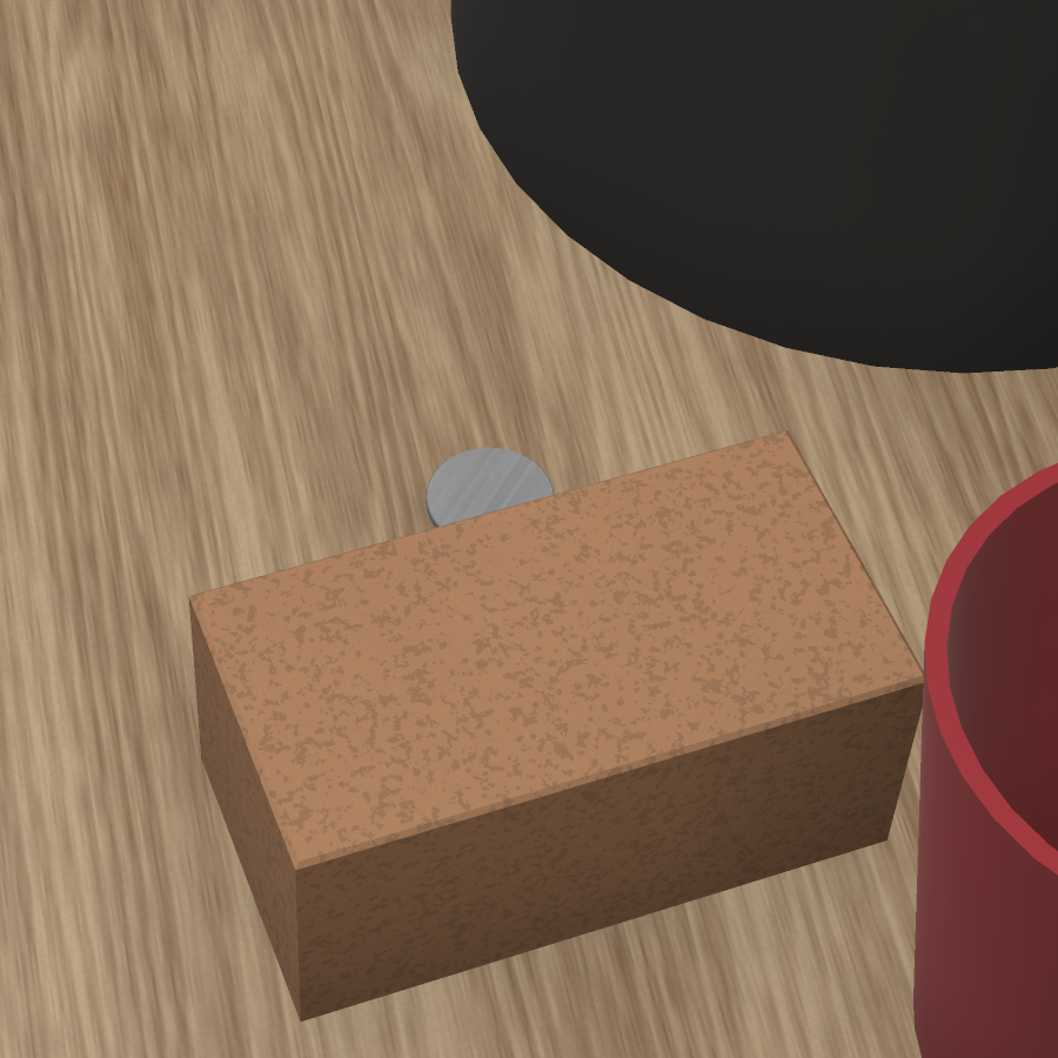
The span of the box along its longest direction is 11.4 centimetres.
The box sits 46.1 centimetres from the camera.
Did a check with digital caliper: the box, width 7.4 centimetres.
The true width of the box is 7.4 centimetres.
